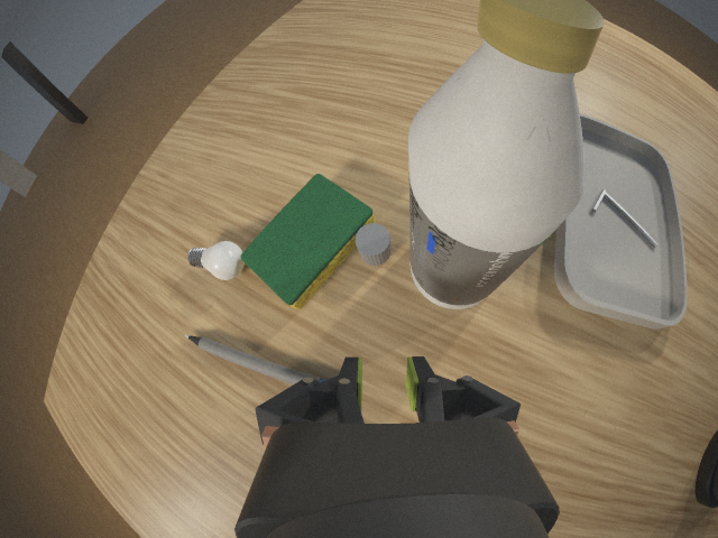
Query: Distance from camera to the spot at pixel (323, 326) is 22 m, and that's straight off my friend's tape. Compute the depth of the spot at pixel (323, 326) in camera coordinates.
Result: I think there's been a mix-up: it looks like 22.4 centimeters, not 22 m.
